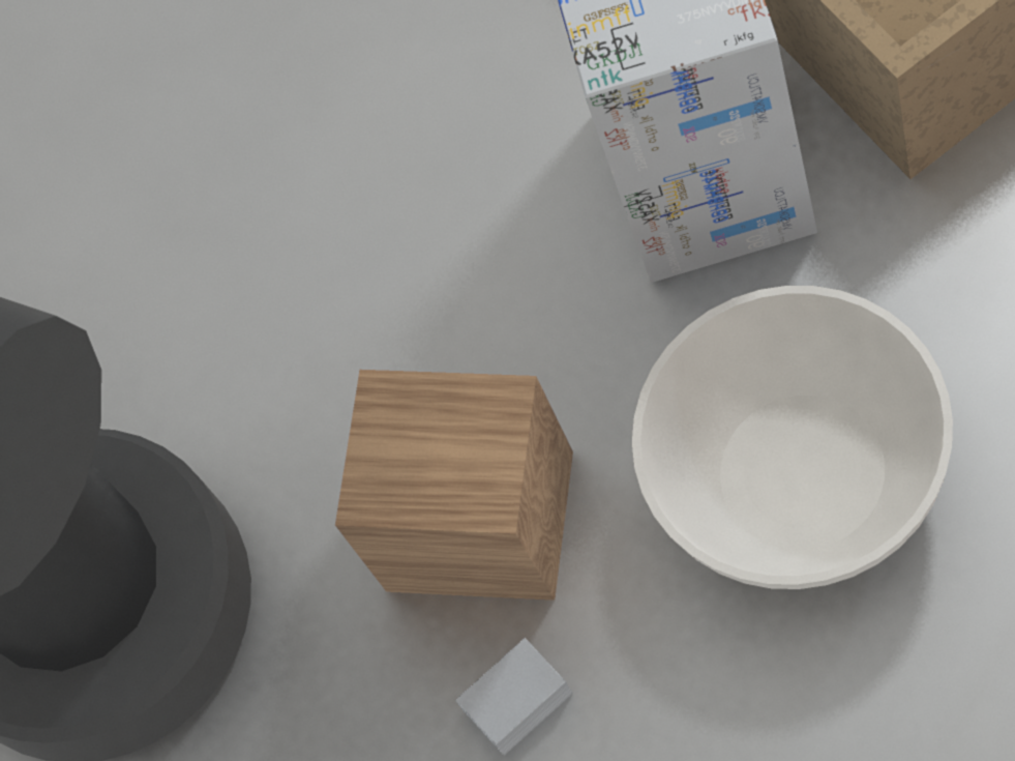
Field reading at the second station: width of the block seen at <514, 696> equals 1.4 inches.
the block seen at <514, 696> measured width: 1.4 inches
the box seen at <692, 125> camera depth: 37.8 inches
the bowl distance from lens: 40.4 inches
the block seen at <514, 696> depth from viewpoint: 38.8 inches
